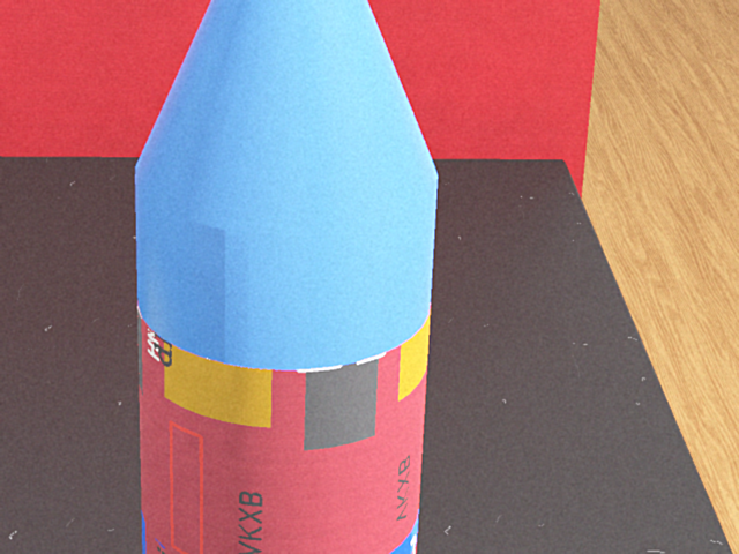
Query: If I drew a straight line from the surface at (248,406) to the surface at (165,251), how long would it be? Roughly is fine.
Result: 4 cm
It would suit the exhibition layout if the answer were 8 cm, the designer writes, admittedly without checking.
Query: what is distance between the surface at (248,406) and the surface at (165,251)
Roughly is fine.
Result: 4 cm
